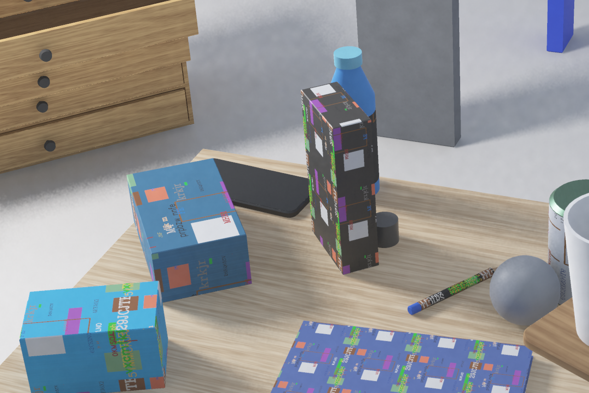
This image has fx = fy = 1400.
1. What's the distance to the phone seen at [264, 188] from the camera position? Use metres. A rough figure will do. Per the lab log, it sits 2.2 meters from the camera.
It's 2.2 meters away.
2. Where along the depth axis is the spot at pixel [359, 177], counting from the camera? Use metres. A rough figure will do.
It's 1.9 meters away.
